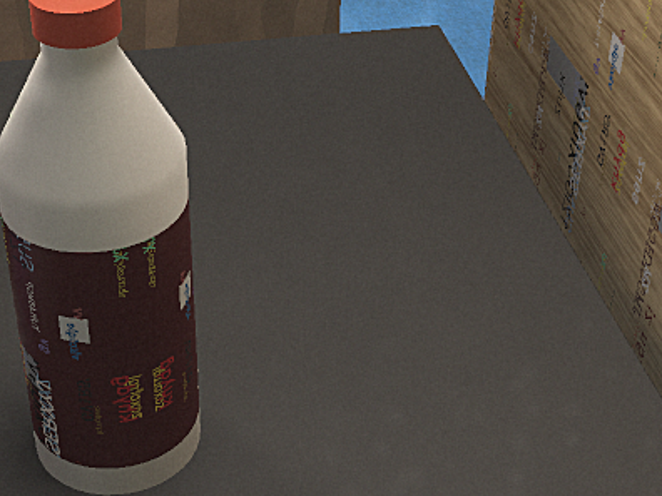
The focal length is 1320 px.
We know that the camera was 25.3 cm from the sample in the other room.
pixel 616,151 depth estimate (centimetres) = 70.4
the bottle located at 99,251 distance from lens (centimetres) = 45.7
